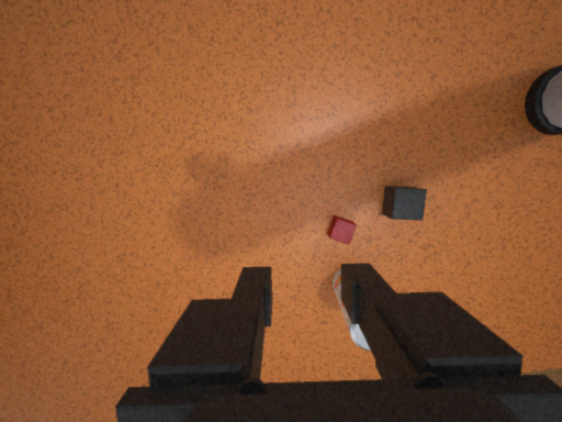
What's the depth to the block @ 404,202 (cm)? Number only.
38
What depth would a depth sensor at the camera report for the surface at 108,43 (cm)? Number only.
39
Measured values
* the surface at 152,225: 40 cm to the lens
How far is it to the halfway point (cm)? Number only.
20
